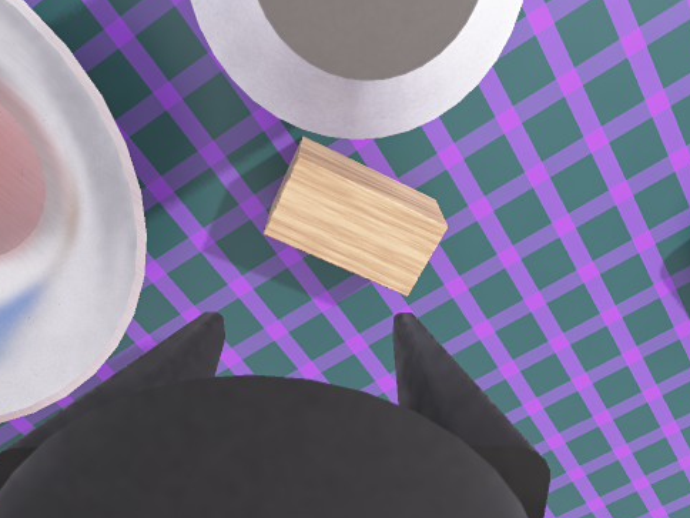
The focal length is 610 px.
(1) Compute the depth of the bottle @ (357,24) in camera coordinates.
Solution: around 80 mm
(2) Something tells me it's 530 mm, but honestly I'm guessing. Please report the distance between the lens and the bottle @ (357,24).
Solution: around 80 mm
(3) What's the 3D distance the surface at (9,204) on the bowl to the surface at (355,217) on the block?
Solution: around 135 mm
